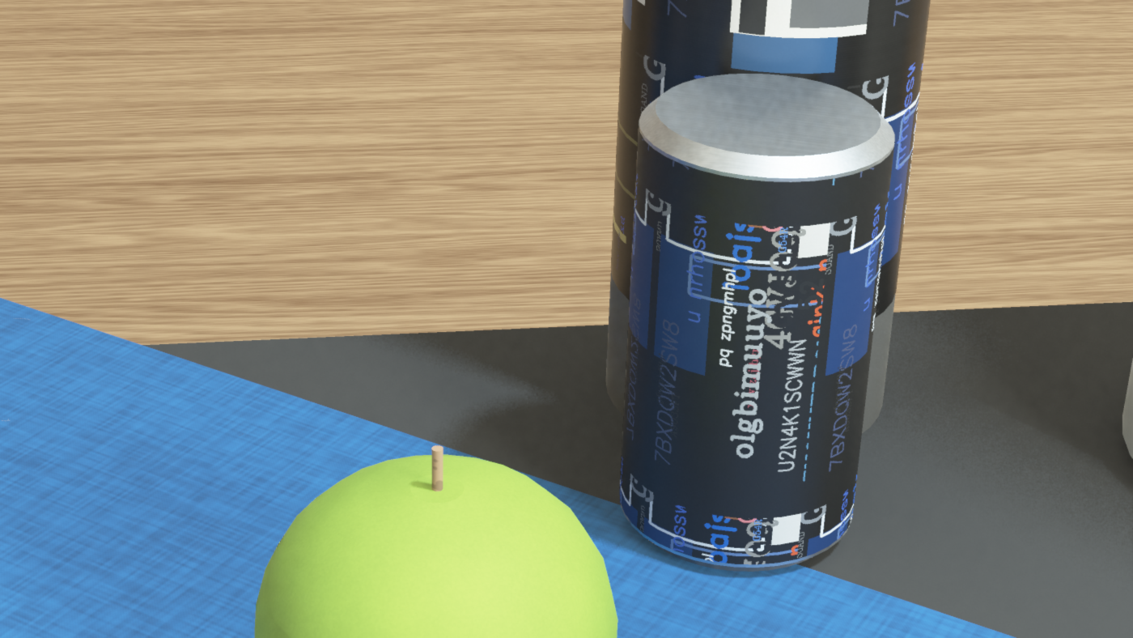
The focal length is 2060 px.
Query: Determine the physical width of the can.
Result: ~65 millimeters.
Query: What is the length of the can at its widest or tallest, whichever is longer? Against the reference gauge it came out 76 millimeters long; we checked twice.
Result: 76 millimeters.
